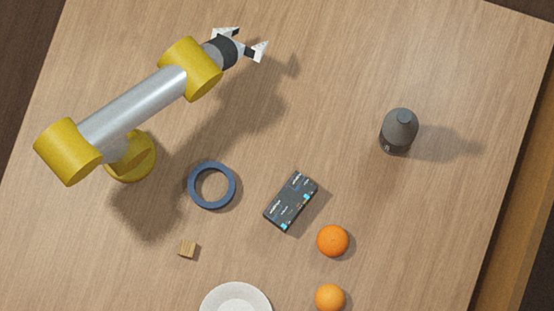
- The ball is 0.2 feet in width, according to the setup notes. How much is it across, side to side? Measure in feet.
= 0.2
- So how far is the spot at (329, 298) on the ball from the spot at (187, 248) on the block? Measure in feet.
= 1
